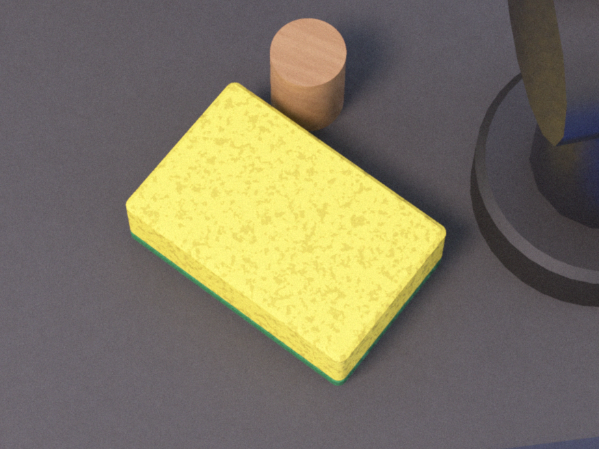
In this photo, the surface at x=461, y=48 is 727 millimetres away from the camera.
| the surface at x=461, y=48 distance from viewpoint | 727 millimetres |
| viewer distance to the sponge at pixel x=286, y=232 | 674 millimetres |
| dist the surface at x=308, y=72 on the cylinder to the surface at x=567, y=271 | 103 millimetres |
